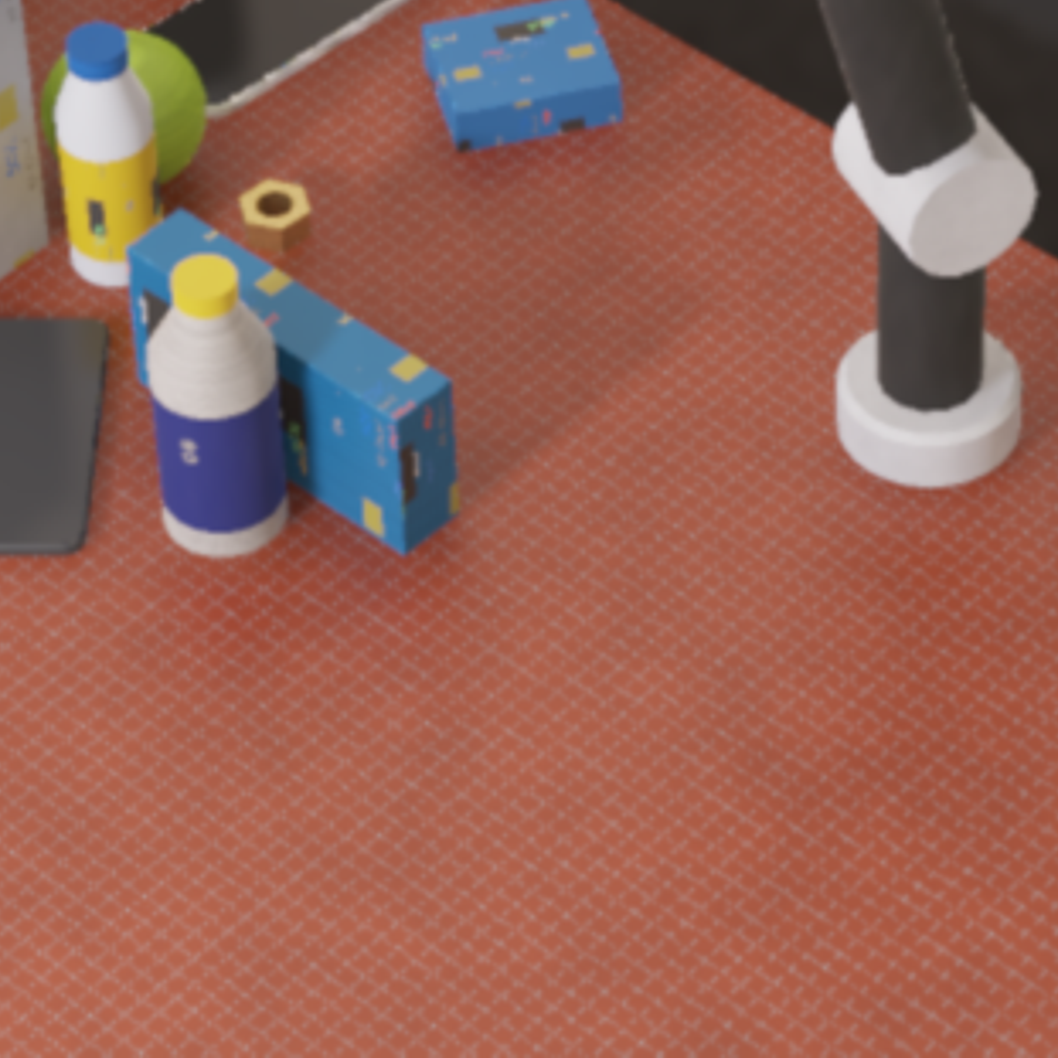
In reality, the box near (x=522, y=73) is 0.09 meters wide.
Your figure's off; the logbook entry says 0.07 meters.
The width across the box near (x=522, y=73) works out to 0.07 meters.
